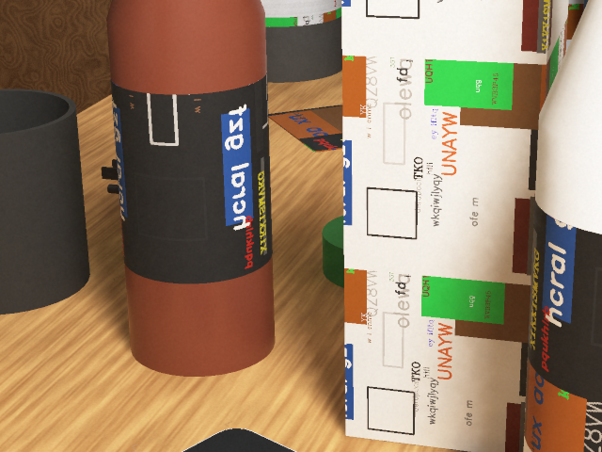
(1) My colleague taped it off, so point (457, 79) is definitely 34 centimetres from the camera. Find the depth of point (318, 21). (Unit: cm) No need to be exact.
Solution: 76
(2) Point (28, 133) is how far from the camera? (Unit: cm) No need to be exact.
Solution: 45
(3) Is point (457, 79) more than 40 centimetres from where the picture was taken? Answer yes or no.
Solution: No
